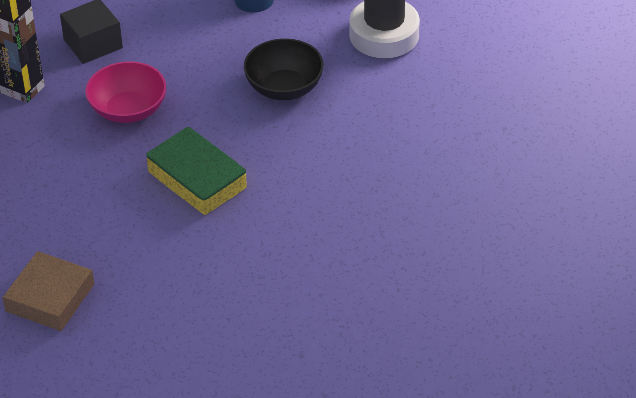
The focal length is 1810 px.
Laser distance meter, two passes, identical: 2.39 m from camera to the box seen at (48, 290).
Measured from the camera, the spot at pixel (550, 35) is 2.78 m away.
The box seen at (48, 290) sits 2.39 m from the camera.
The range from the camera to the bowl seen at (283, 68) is 2.73 m.
